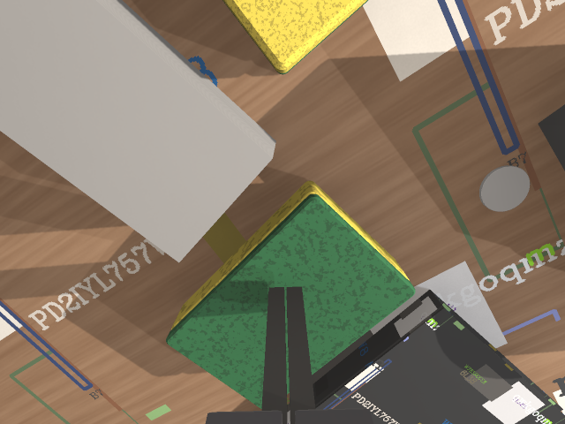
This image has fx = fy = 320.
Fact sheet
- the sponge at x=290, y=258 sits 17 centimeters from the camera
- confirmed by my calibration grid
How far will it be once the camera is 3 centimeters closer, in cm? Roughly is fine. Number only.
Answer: 14
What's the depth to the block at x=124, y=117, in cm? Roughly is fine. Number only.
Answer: 13
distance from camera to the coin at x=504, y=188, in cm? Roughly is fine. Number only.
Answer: 19
